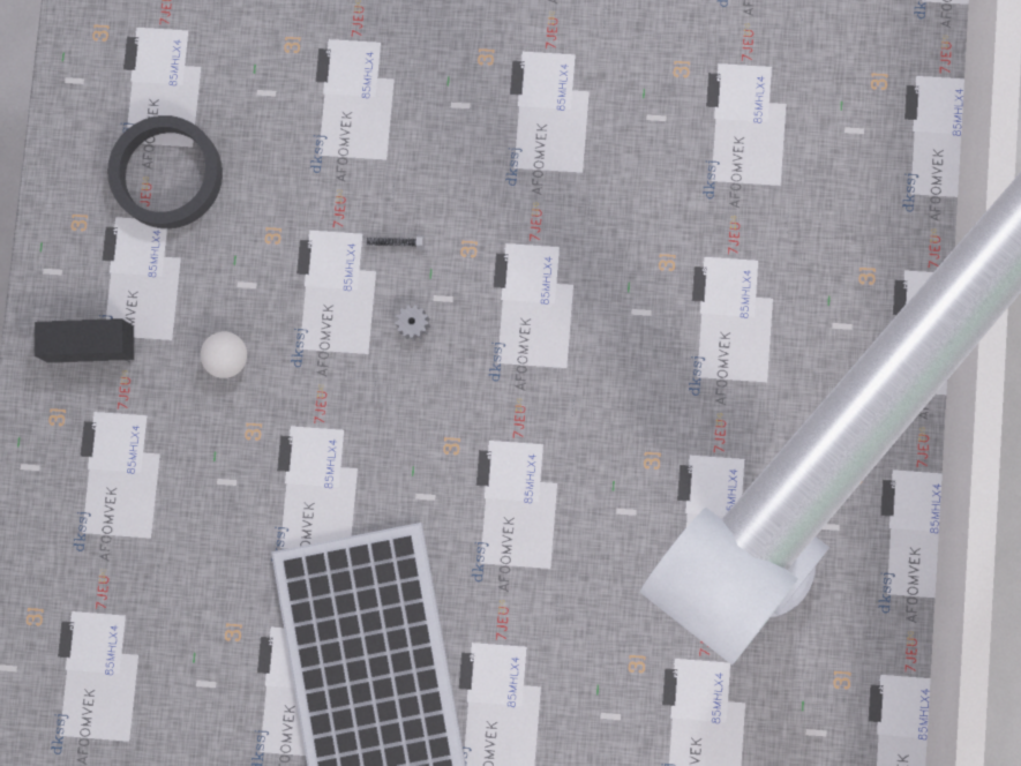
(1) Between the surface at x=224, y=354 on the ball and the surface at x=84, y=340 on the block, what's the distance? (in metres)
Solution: 0.12 m
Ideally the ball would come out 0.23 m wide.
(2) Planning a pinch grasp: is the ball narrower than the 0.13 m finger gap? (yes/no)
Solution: yes
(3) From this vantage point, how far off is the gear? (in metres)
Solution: 2.1 m
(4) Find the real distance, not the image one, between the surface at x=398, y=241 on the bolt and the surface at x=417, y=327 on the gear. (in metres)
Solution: 0.08 m
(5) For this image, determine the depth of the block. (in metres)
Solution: 2.09 m
